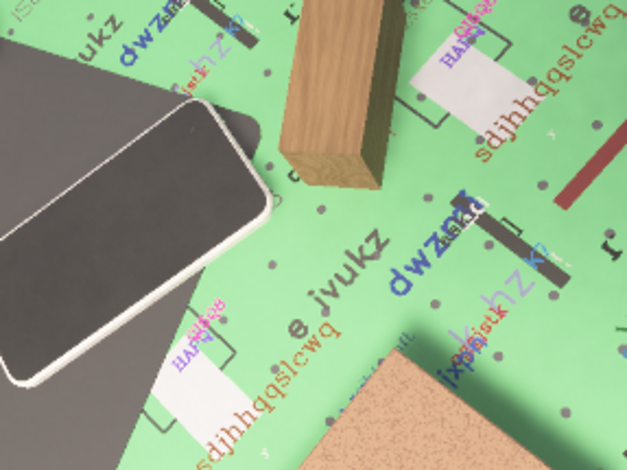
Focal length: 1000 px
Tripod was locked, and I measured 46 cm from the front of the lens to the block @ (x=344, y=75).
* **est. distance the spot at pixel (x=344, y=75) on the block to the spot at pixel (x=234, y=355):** 15 cm
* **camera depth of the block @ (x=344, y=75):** 46 cm
